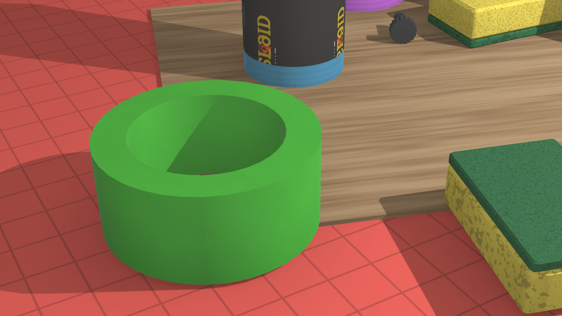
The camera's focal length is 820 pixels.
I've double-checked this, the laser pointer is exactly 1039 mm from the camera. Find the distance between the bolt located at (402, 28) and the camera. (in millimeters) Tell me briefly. Depth: 585 mm.
